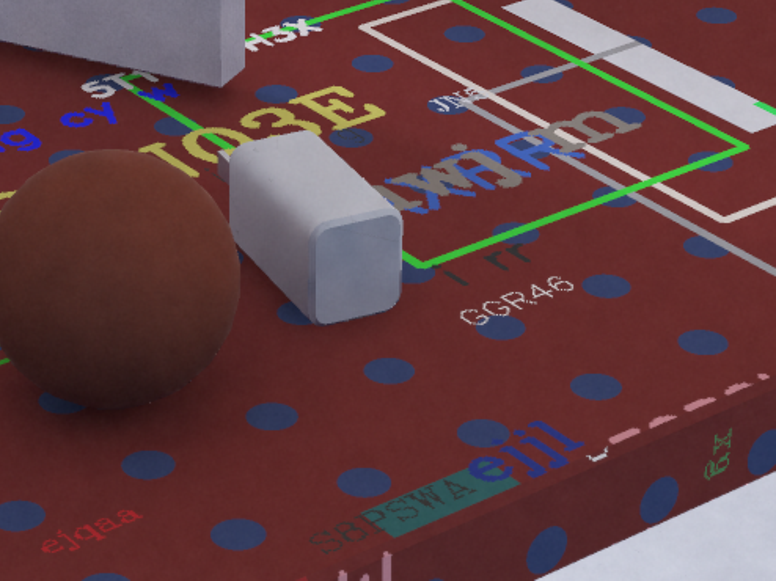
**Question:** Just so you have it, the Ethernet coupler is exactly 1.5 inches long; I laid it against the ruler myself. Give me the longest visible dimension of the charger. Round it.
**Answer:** 2 inches

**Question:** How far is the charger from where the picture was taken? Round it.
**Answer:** 26 inches

